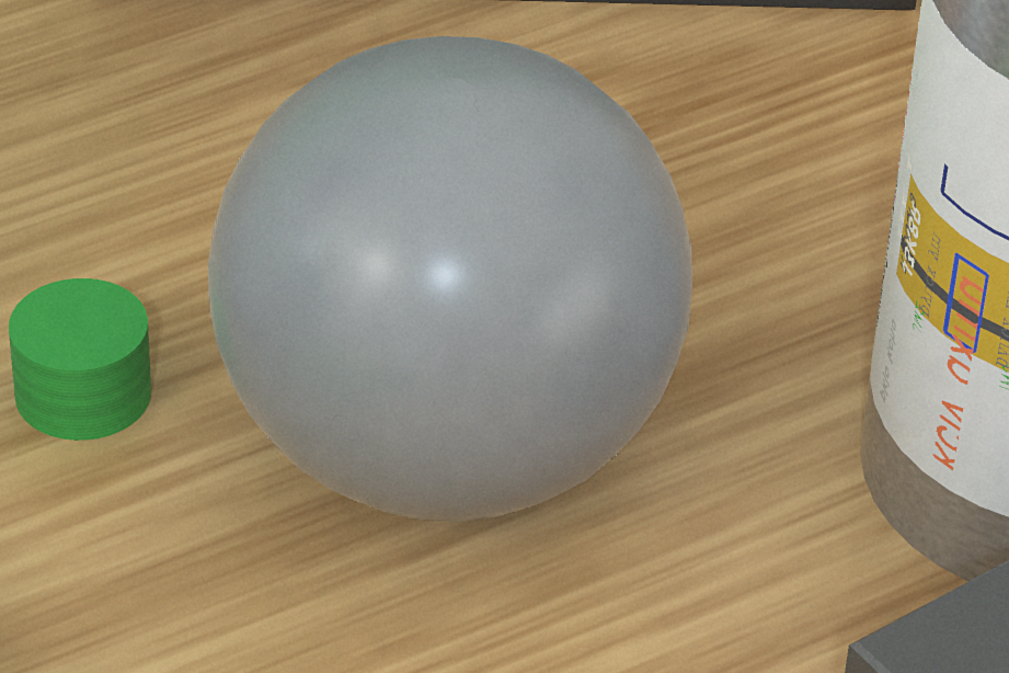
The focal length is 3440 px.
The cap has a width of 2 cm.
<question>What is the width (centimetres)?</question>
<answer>2 cm.</answer>
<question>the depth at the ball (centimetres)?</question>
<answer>45 cm.</answer>
